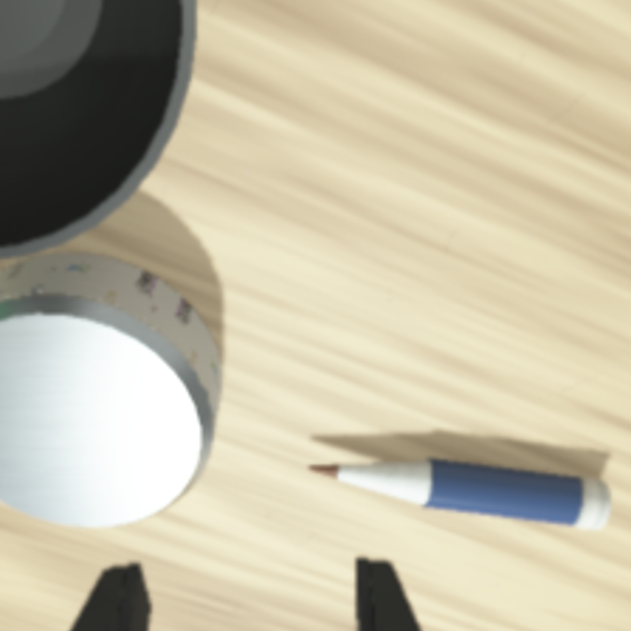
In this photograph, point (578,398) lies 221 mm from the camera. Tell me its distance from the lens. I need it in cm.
22.1 cm
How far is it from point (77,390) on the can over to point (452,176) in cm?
9.6 cm
